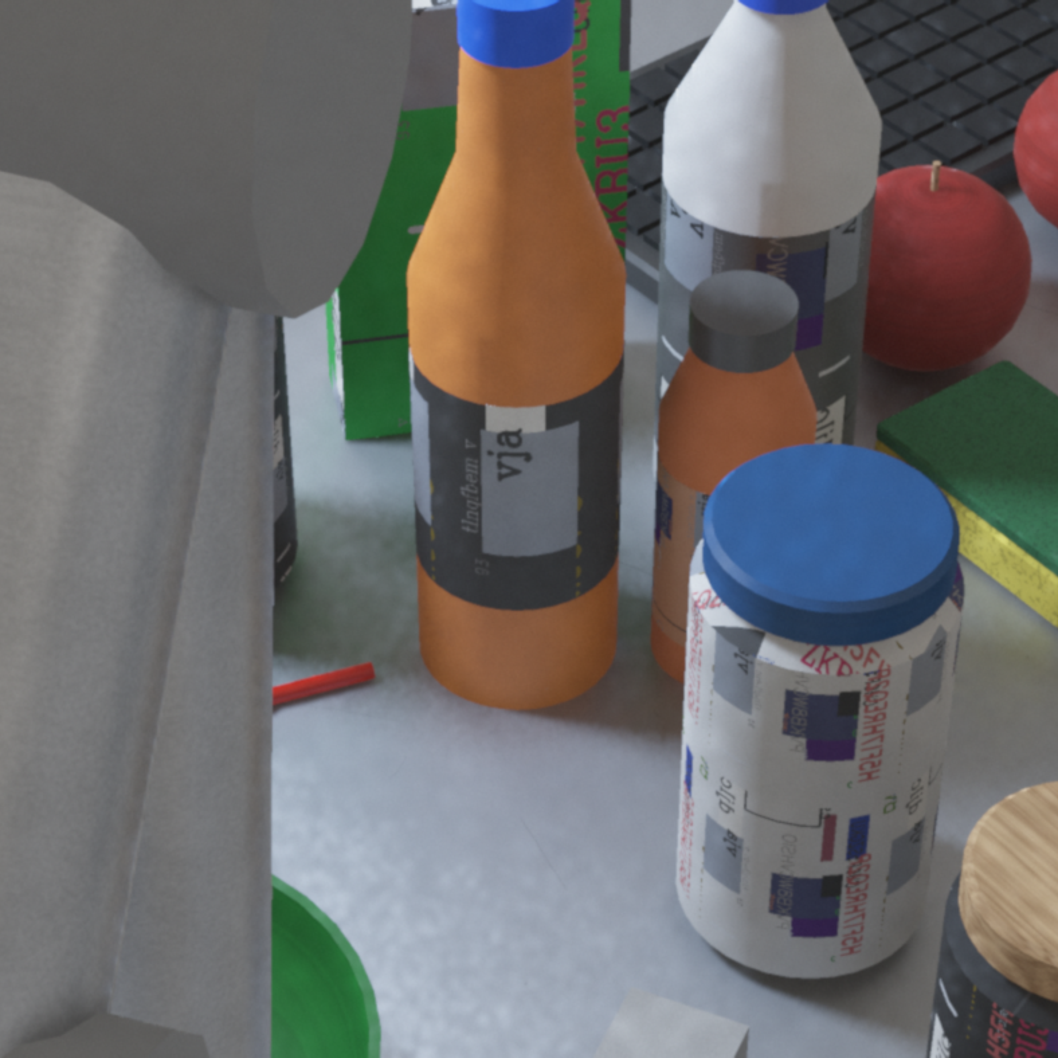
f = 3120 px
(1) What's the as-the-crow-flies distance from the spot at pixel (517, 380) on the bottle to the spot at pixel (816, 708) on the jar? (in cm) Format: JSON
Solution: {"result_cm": 13.3}
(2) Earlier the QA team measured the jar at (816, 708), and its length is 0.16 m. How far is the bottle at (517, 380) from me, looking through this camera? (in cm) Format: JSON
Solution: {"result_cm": 92}
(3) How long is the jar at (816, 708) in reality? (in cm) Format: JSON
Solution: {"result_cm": 16}
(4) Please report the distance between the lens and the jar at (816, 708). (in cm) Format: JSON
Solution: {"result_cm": 84.3}
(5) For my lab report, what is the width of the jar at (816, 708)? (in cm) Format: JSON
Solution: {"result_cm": 7.3}
